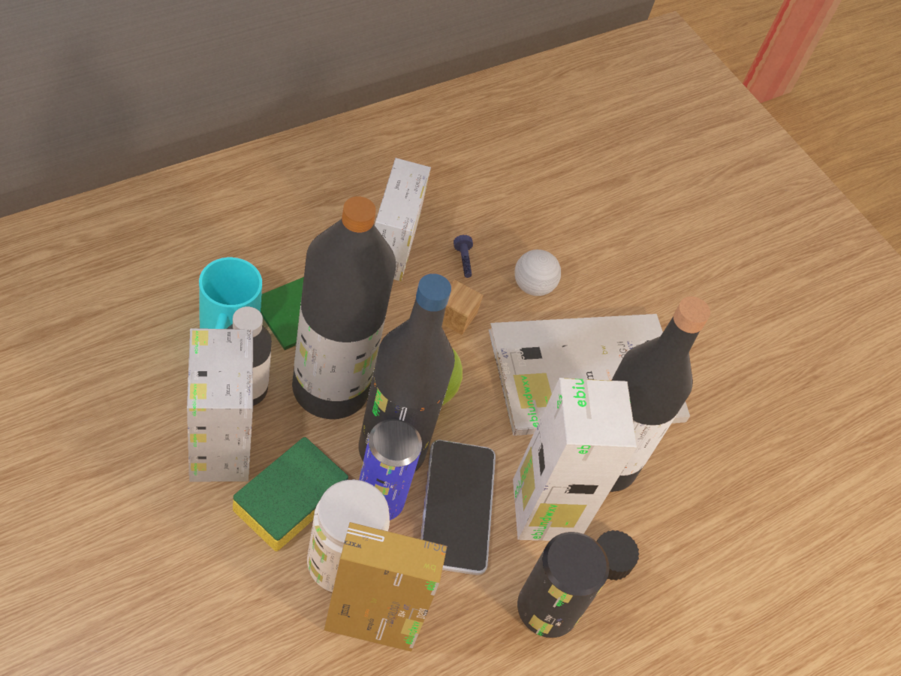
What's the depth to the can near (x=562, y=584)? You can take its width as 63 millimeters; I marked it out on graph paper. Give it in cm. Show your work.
Physical size ≈ 6.3 cm (your figure)
Edge pixels: (534, 566), (590, 603)
Apparent size = √((590 − 534)² + (603 − 566)²) = 67 px
Focal length ≈ 1180 px
Distance = focal length × physical size ÷ apparent size = 1180 × 6.3 ÷ 67 = 111.0 cm
